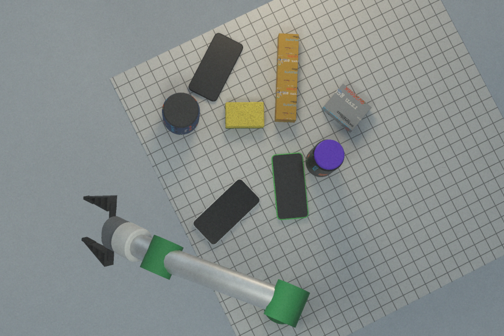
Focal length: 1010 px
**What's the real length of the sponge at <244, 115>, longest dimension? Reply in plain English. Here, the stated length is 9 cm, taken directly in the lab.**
9 cm.

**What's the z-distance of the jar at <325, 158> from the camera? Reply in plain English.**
The camera is 221 cm from the jar at <325, 158>.

